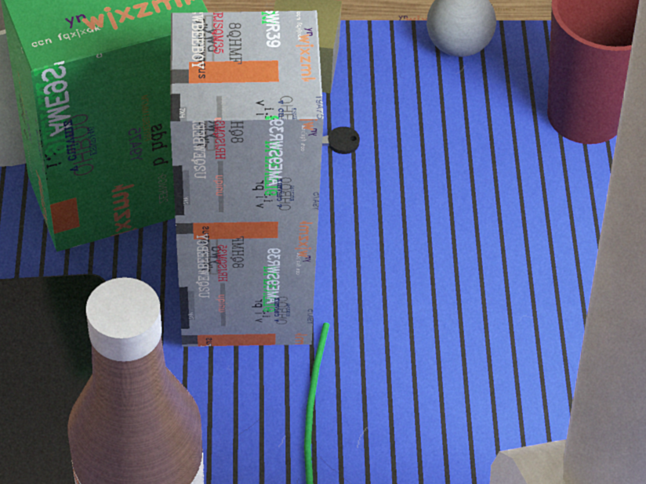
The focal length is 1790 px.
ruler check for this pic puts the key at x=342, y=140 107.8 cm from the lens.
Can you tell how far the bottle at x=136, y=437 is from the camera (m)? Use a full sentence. The z-distance from the camera to the bottle at x=136, y=437 is 0.765 m.
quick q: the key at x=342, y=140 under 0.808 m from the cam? no
